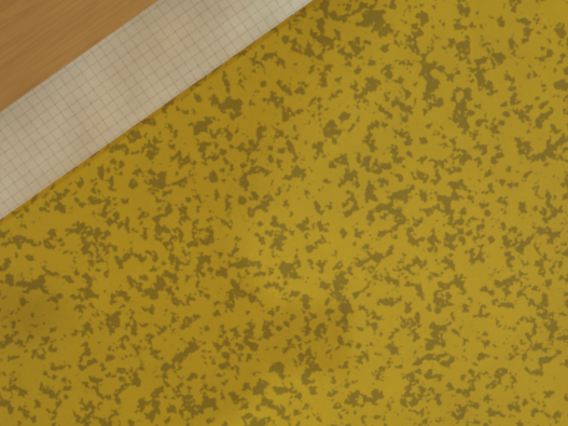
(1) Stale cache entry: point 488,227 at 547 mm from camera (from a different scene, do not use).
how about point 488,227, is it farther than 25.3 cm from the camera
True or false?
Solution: false
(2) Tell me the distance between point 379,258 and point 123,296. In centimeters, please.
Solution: 8.1 cm
